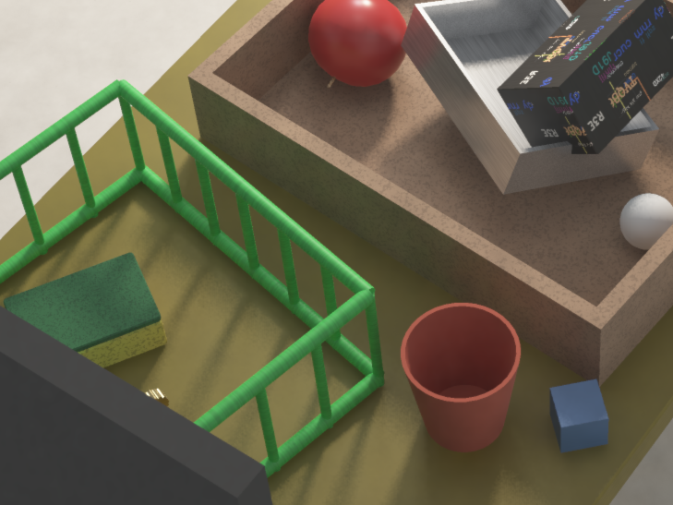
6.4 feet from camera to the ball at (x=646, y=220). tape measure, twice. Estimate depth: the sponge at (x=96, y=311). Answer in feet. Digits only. 6.4
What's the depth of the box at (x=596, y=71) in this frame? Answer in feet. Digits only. 6.3
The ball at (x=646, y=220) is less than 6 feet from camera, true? No.
